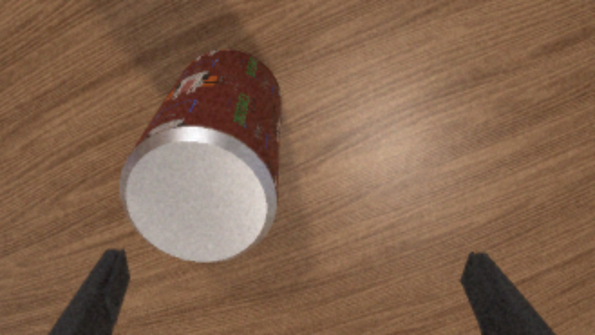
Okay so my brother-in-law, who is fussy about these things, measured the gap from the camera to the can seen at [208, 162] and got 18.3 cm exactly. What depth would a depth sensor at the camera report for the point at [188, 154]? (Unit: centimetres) 18.1 cm
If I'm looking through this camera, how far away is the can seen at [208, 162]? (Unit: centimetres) 18.3 cm
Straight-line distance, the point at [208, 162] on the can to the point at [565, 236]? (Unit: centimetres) 31.3 cm
